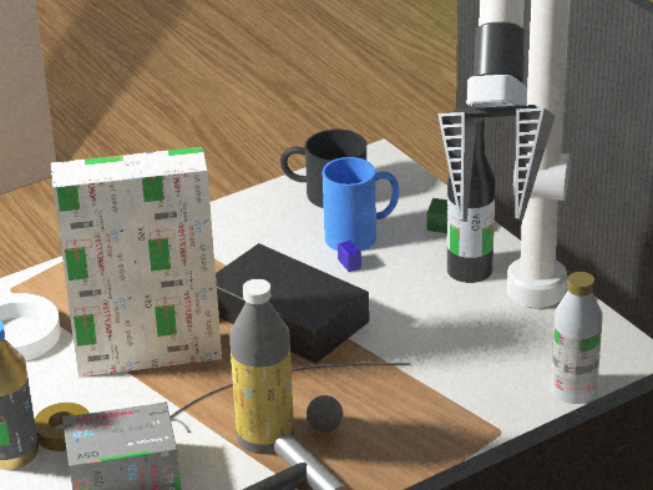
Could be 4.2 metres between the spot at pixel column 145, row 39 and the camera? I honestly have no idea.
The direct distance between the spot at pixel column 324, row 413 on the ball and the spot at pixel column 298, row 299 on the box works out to 0.21 metres.
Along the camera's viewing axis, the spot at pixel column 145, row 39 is 4.59 metres out.
